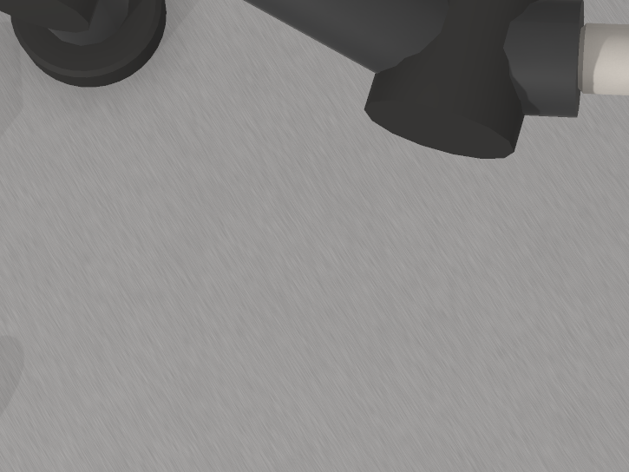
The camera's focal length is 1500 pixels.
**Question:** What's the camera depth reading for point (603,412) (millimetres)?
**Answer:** 1153mm

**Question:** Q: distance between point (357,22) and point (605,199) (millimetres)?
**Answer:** 412mm

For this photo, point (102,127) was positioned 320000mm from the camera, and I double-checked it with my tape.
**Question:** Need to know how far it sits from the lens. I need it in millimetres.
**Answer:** Roughly 1215mm. The 320000mm figure must have the wrong number or unit.

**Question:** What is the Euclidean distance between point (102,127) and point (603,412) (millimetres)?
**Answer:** 455mm

